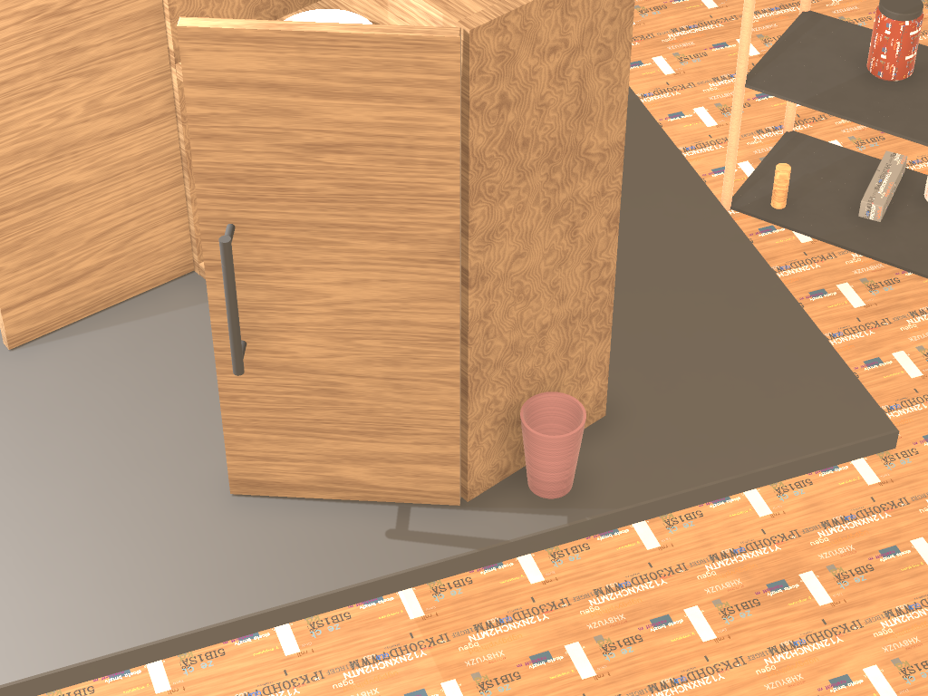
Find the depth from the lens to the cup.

about 1.94 m

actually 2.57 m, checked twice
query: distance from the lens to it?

2.57 m

